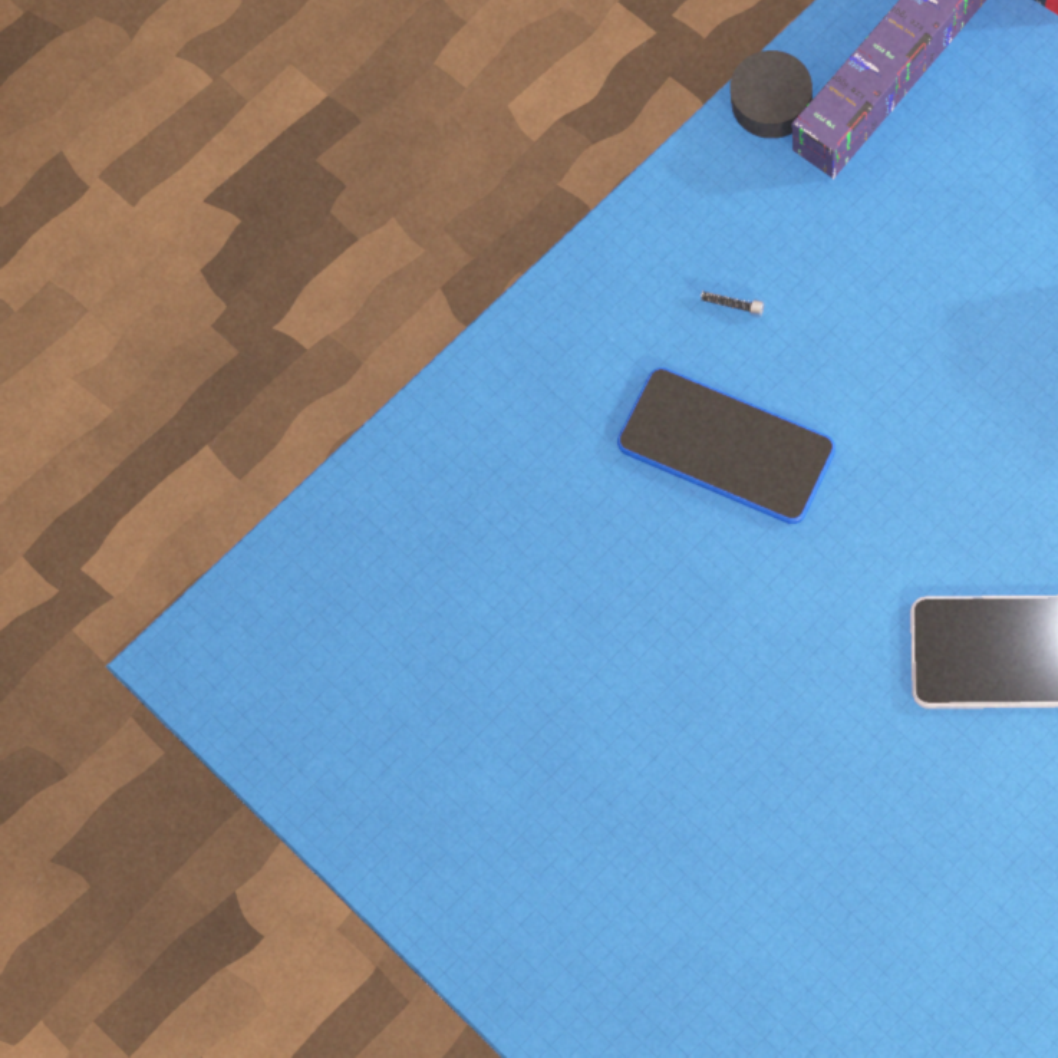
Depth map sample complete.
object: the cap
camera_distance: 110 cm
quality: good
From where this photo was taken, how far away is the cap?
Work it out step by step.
Distance from the camera = 110.0 cm, as given
So the depth is 110.0 cm.
